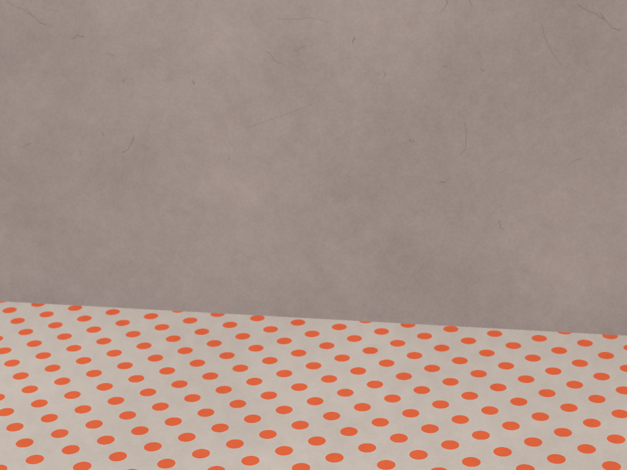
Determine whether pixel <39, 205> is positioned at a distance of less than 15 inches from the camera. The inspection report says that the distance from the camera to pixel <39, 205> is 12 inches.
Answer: yes
